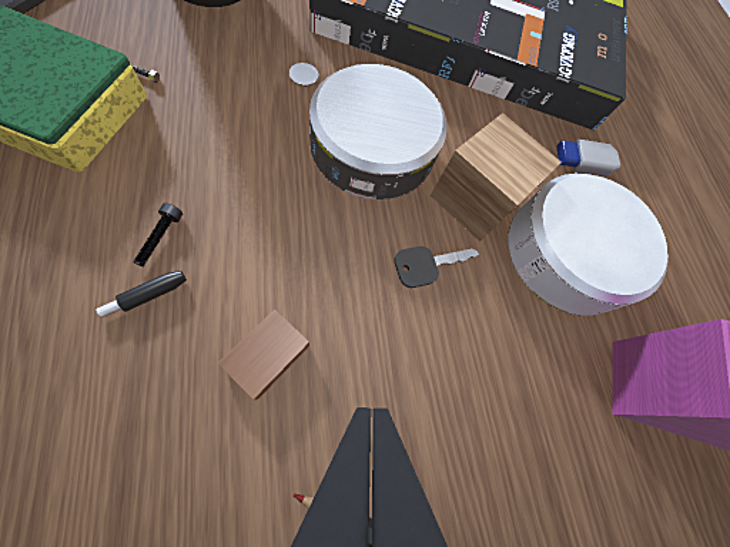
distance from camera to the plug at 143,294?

17.7 centimeters

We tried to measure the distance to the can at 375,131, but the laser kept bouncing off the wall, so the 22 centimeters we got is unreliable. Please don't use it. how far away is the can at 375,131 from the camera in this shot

20.2 centimeters

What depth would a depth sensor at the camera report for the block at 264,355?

17.1 centimeters

